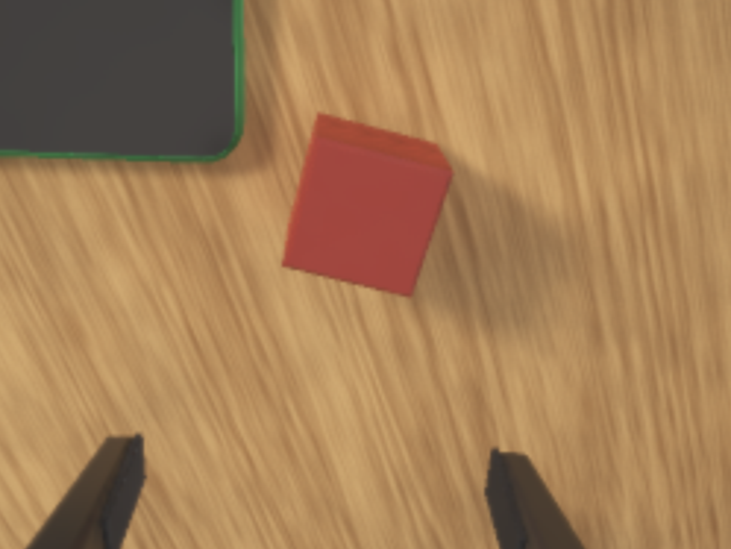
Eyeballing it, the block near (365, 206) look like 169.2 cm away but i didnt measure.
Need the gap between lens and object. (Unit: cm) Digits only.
18.1
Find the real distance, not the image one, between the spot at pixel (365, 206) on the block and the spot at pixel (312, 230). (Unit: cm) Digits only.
1.4
